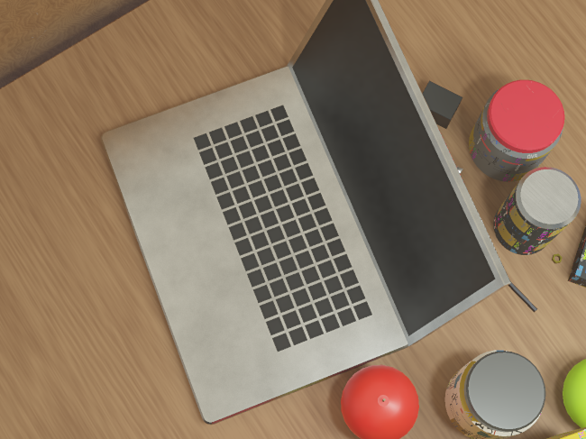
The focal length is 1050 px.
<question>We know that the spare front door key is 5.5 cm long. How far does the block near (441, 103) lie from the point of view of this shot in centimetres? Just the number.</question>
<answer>119.1</answer>
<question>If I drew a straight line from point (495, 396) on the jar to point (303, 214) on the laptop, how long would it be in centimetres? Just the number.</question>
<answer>29.6</answer>
